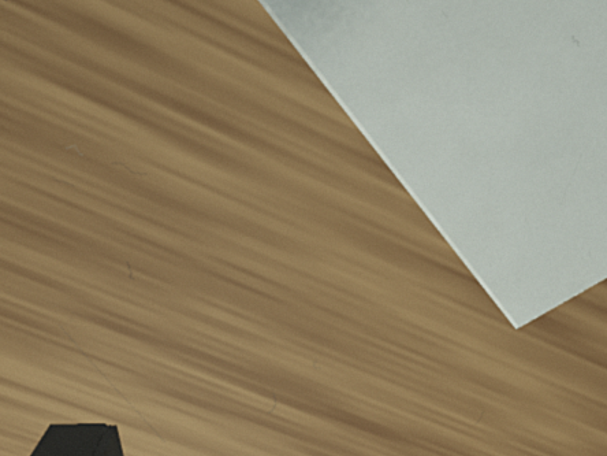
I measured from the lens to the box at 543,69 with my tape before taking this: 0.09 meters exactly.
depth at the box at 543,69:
0.09 meters.
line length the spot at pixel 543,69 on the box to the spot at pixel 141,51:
0.08 meters.
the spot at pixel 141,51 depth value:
0.13 meters.
